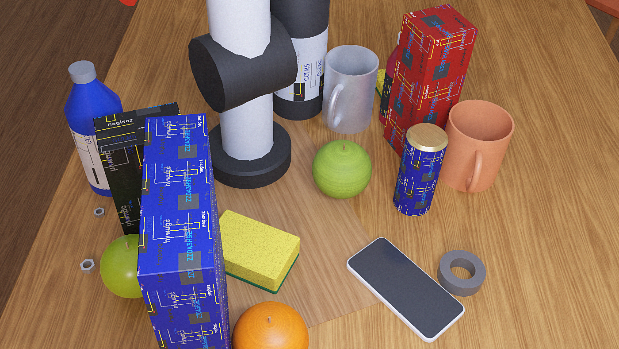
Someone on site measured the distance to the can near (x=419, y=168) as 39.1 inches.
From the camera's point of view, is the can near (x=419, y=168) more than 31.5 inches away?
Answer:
Yes.
